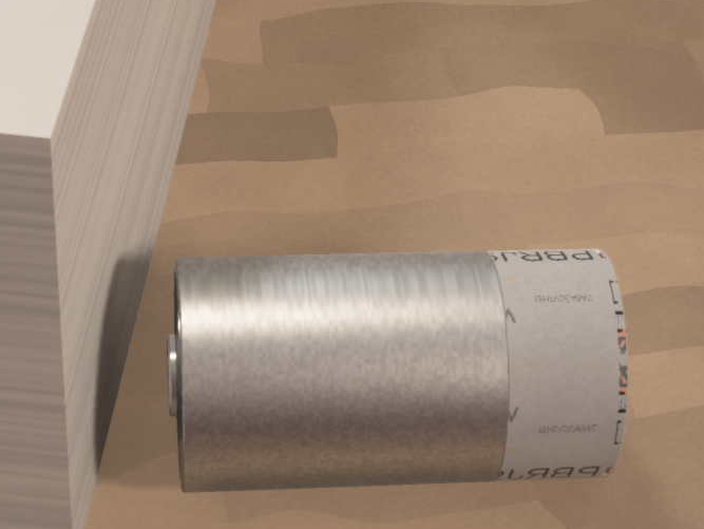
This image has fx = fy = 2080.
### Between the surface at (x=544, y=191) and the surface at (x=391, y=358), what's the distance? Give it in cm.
8.3 cm

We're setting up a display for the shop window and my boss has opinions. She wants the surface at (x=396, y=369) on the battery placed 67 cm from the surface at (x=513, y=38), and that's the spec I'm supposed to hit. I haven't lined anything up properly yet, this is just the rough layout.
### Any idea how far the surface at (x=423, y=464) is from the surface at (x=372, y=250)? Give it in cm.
6.2 cm

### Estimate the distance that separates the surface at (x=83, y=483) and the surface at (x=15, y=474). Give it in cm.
1.5 cm

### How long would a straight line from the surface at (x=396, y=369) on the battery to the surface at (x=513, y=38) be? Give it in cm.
12.3 cm

